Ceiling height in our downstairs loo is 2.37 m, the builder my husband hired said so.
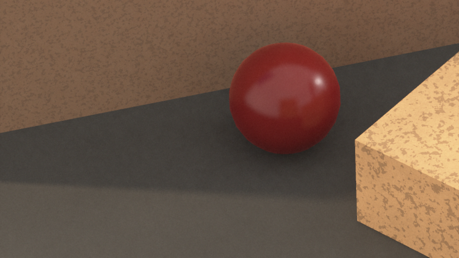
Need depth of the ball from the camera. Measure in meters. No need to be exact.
Approx. 0.8 m
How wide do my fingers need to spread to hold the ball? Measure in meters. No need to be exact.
Approx. 0.04 m
